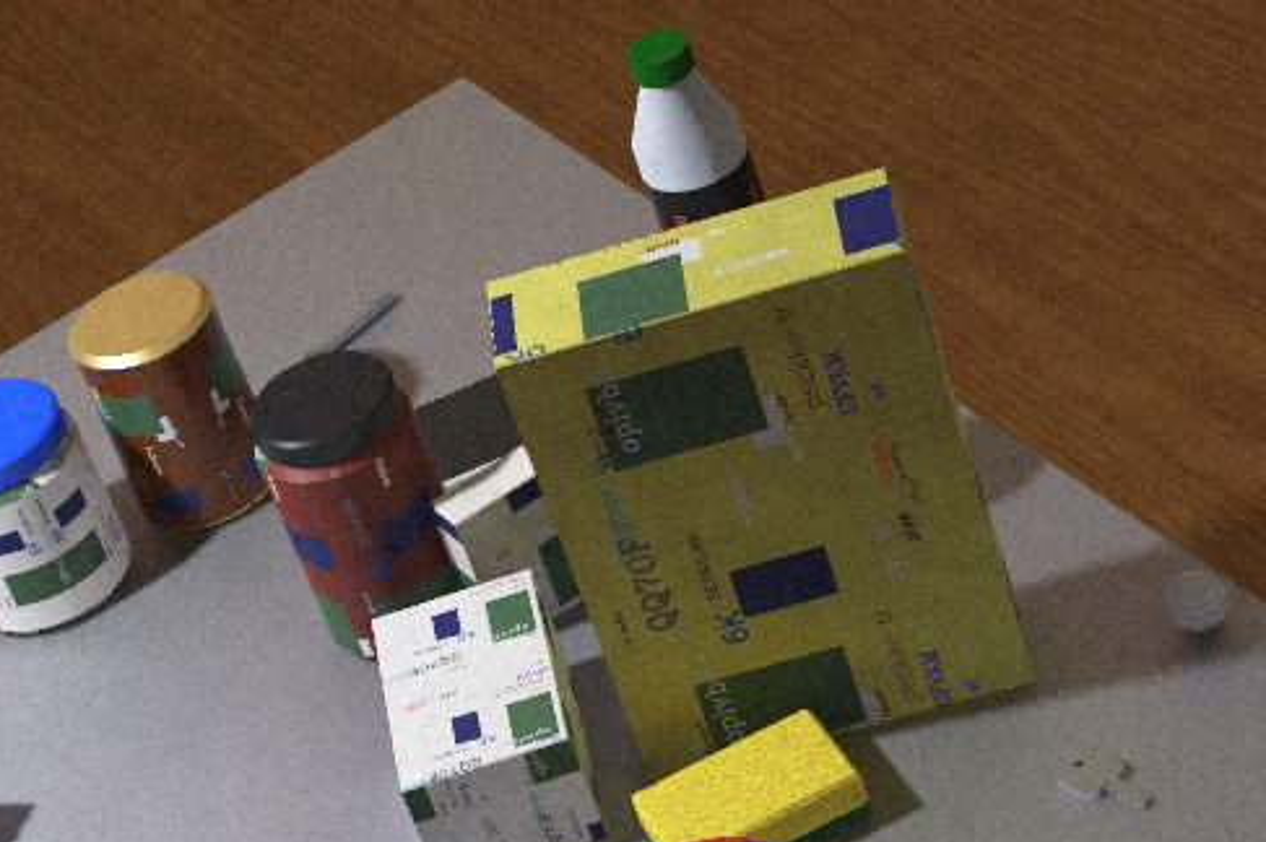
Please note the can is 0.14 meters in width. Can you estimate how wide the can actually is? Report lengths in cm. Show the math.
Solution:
True size ≈ 14.0 cm (given)
No estimate is needed, so the answer is 14.0 cm.
